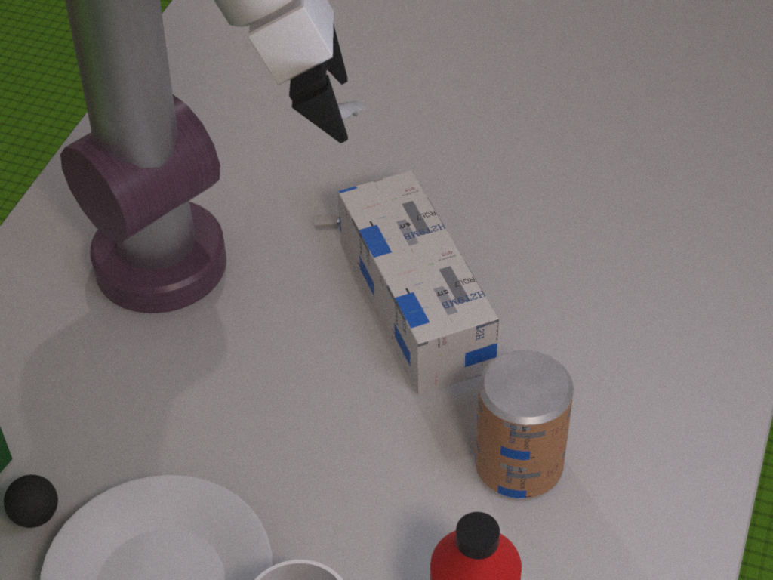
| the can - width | 72 mm |
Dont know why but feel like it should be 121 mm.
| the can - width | 72 mm |
